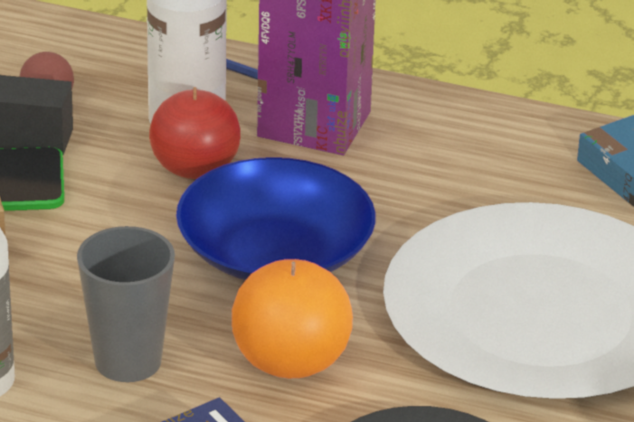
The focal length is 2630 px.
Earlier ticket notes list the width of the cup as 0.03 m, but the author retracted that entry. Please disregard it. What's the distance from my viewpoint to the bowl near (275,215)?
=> The depth is 1.94 m.
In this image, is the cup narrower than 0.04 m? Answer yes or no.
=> no
